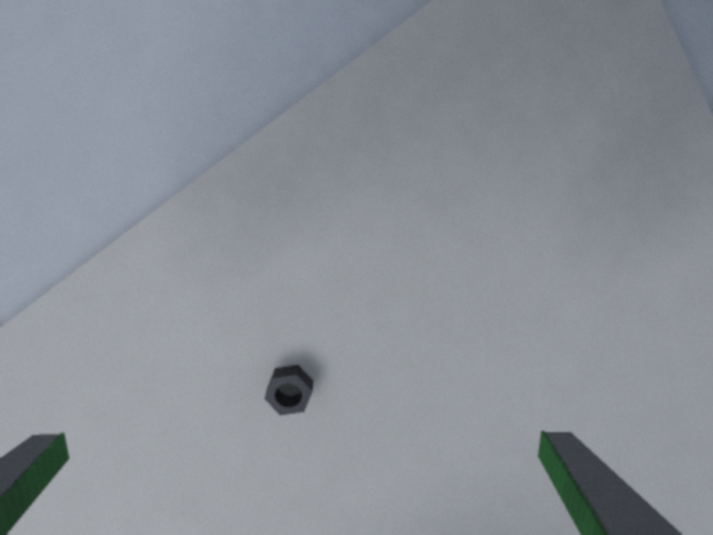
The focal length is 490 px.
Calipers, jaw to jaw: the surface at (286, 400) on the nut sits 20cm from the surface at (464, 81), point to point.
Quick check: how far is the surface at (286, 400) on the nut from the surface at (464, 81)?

20cm

